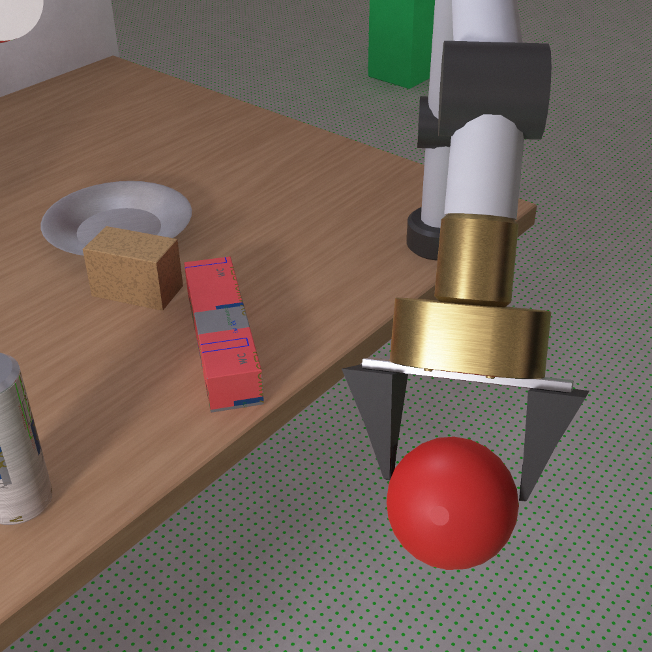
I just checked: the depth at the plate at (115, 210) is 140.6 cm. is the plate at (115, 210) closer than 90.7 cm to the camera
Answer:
Nope.
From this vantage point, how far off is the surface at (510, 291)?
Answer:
66.4 cm.
